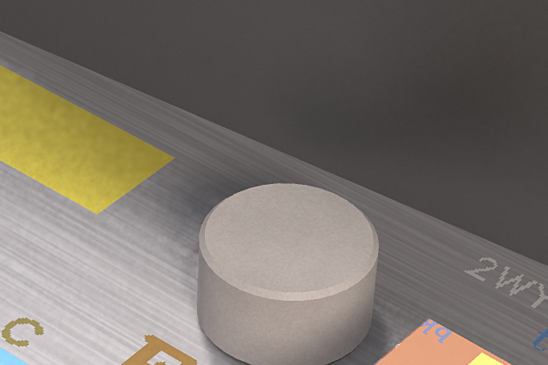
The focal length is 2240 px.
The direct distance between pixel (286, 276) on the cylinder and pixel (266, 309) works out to 0.9 centimetres.
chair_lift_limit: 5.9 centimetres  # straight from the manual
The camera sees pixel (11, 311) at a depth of 53.8 centimetres.
